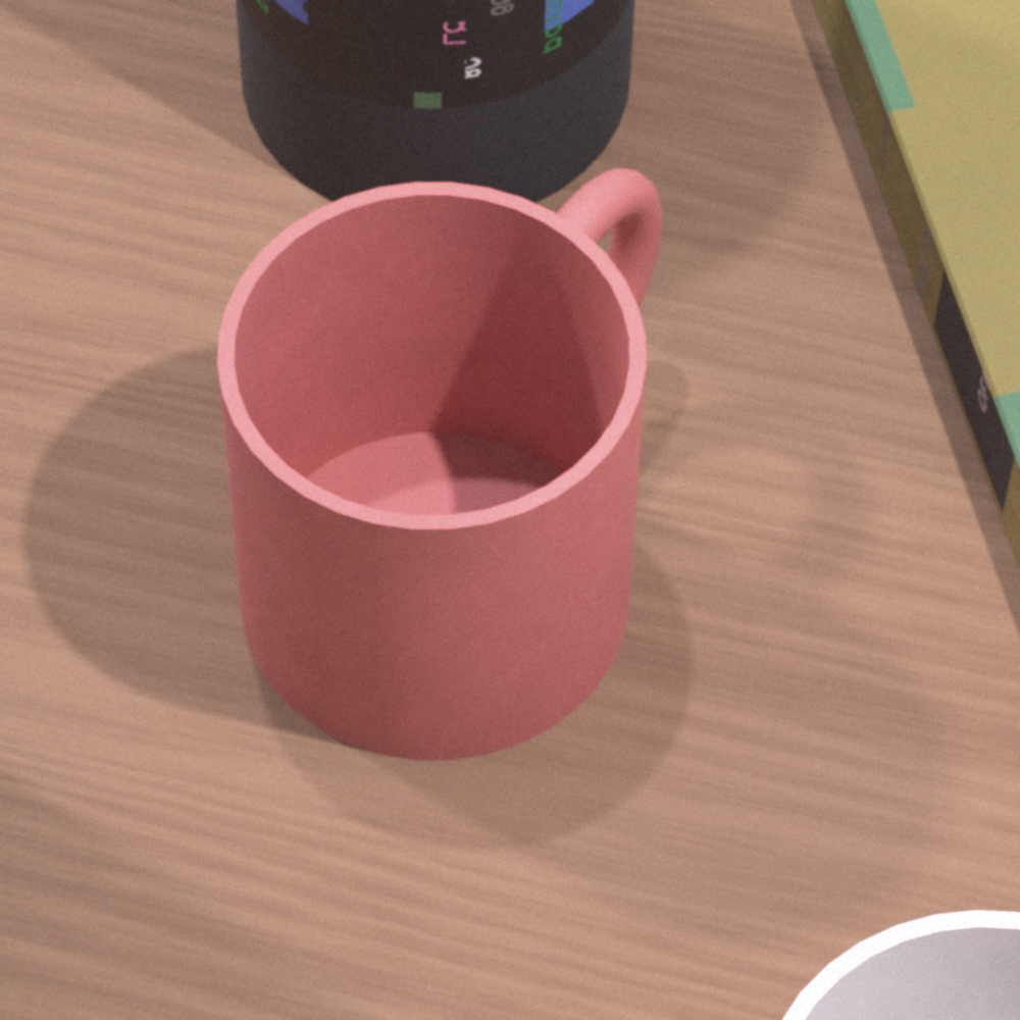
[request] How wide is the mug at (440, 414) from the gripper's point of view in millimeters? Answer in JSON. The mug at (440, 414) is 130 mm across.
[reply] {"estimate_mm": 130}
